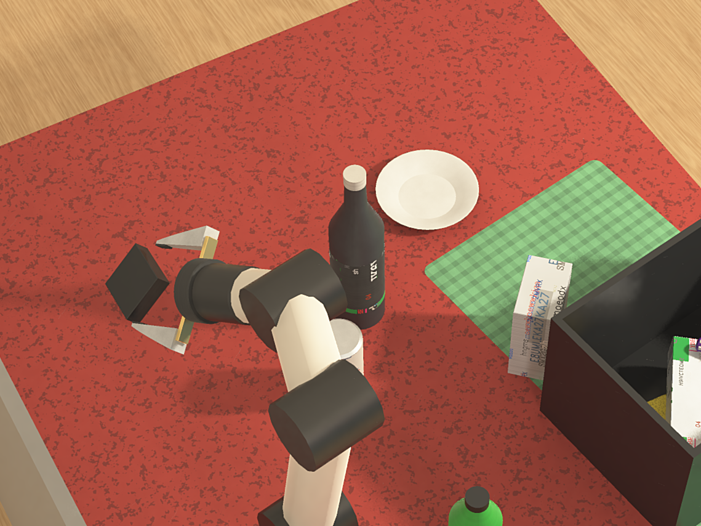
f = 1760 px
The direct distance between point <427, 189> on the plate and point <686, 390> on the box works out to 1.7 ft.
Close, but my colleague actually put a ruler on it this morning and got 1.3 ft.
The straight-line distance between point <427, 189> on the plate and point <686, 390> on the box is 1.3 ft.
